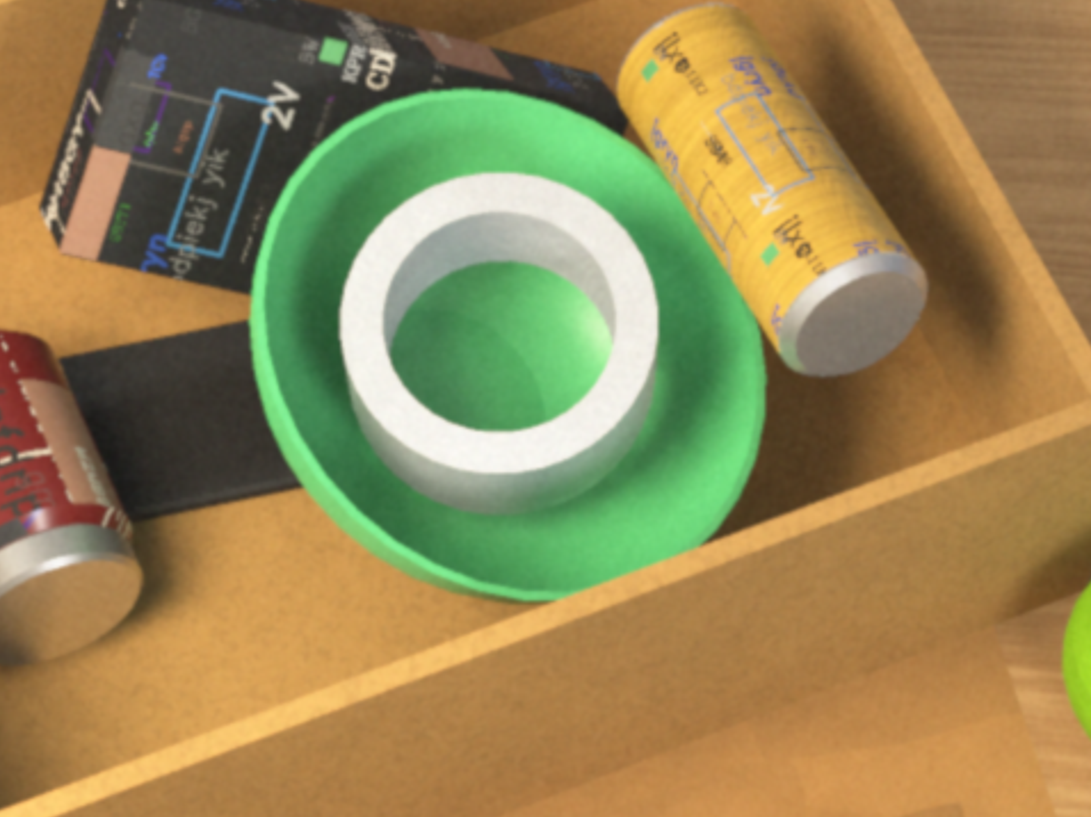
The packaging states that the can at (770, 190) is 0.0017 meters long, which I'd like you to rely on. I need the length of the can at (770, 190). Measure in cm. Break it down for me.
0.0017 meters can't be right, so I'll go by the picture.
Depth ≈ 146.4 cm
Edge pixels: (658, 21), (882, 357)
Size in pixels = √((882 - 658)² + (357 - 21)²) = 404 px
Focal length ≈ 4480 px
Physical size = depth × size in pixels / focal length = 146.4 × 404 / 4480 = 13.2 cm
